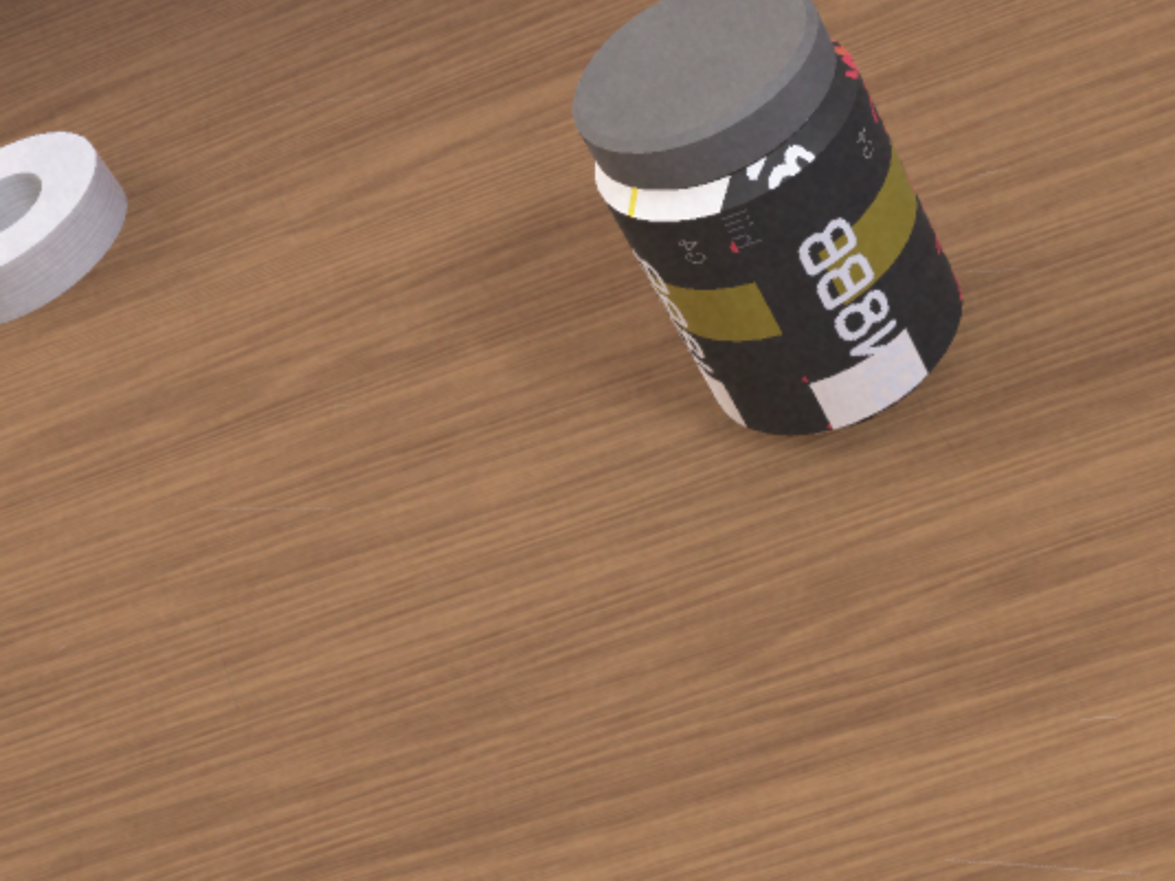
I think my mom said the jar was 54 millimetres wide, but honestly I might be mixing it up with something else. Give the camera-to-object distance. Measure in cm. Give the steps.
True size ≈ 6.3 cm
Edge pixels: (644, 270), (892, 146)
Size in pixels = √((892 - 644)² + (270 - 146)²) = 277 px
Focal length ≈ 2790 px
Distance from the camera = focal length · true size / size in pixels = 2790 · 6.3 / 277 = 63.5 cm
